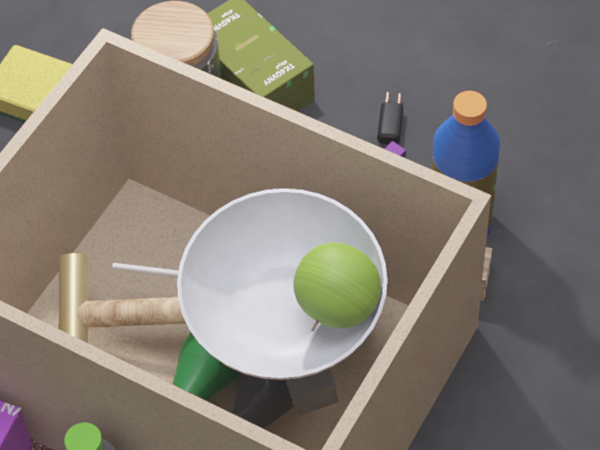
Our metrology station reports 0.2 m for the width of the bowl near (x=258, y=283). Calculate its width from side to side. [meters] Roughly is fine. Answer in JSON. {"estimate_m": 0.2}
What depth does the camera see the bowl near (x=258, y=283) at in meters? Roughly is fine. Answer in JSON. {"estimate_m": 1.8}
